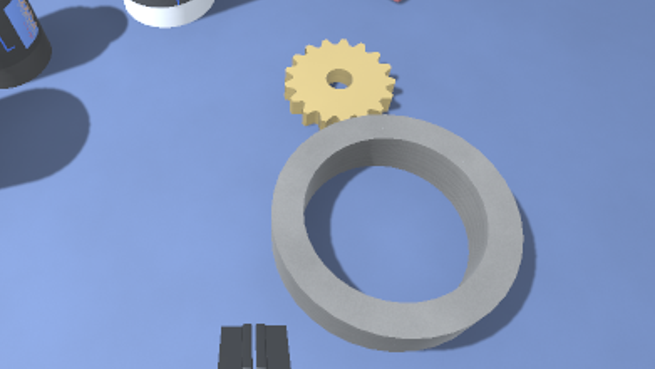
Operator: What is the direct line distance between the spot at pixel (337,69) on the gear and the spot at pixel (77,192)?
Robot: ~148 mm
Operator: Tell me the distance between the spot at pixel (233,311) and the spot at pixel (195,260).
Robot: Somewhere around 29 mm.
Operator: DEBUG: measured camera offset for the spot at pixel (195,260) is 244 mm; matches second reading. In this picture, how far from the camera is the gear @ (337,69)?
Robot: The depth is 298 mm.
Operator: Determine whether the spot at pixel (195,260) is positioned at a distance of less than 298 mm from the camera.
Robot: yep
